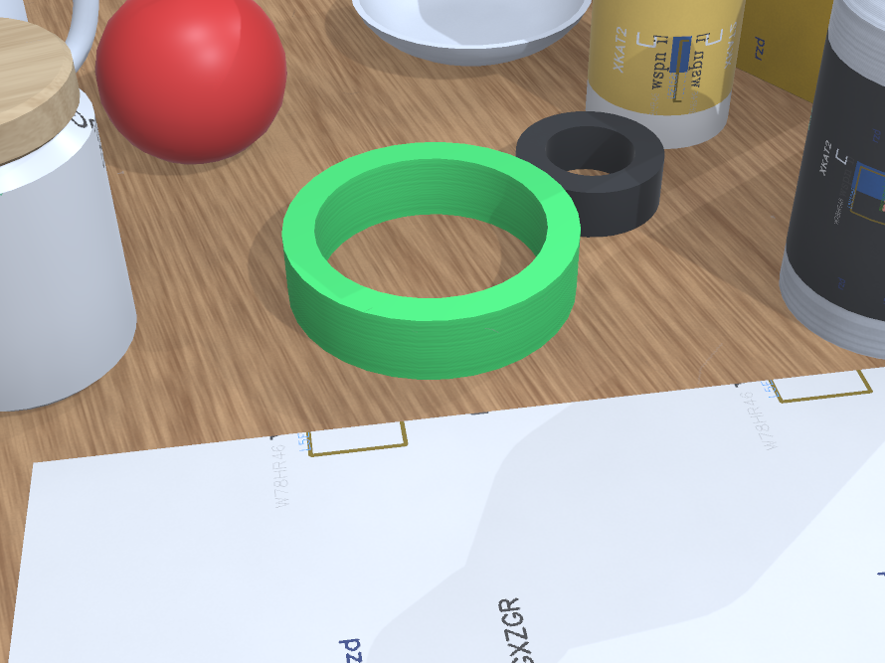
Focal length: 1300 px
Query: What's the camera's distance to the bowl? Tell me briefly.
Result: Somewhere near 58.8cm.
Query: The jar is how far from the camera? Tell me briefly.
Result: 34.7cm.
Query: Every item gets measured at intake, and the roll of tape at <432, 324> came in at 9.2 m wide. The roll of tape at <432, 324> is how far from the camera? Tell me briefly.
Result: Roughly 38.7cm.
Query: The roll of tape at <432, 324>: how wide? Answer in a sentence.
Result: I think there's been a mix-up: it looks like 9.2cm, not 9.2 m.
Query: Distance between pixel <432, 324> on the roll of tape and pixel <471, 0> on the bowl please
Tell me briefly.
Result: Approximately 24.5cm.
